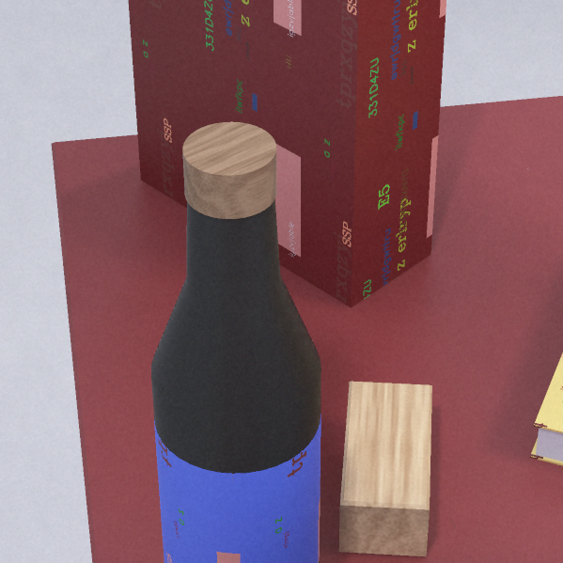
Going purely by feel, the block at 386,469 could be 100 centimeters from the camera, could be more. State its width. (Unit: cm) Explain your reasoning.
Distance from the camera ≈ 73.9 cm
Endpoints: (343, 466), (430, 470)
Size in pixels = √((430 - 343)² + (470 - 466)²) = 87 px
Focal length ≈ 1780 px
Real size = distance from the camera × size in pixels / focal length = 73.9 × 87 / 1780 = 3.6 cm
